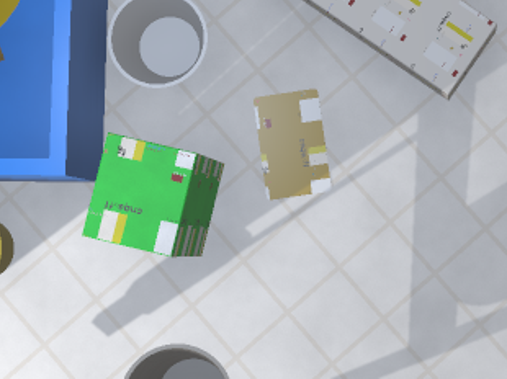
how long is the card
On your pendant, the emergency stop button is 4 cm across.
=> 8 cm.
